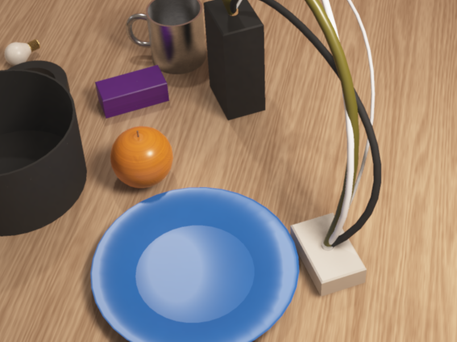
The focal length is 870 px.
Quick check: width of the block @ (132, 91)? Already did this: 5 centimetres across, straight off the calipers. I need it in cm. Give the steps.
Actual span ≈ 5.0 cm (from the question)
Answer: 5.0 cm
